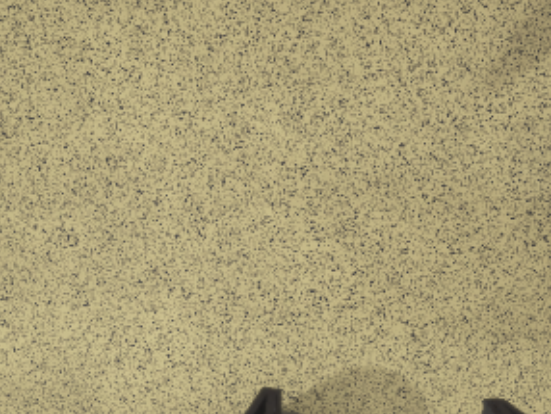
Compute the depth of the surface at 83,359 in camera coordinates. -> 32.7 cm
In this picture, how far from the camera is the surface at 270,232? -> 30.4 cm
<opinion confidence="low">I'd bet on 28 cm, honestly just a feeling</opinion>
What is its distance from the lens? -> 30.4 cm
